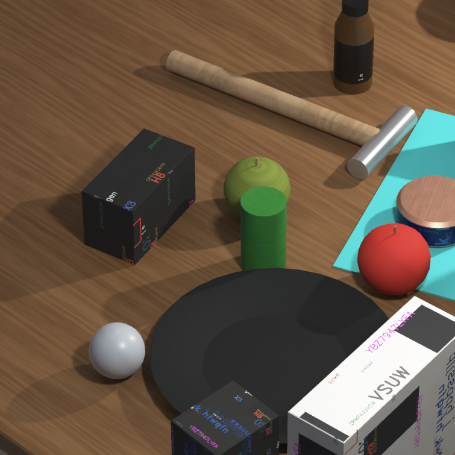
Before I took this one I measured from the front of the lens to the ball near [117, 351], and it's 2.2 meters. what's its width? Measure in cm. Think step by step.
Distance from the camera ~ 220.0 cm (given)
Endpoints: (88, 350), (144, 350)
Size in pixels = 144 - 88 = 56 px
Focal length ~ 2580 px
Physical size = distance from the camera * size in pixels / focal length = 220.0 * 56 / 2580 = 4.8 cm
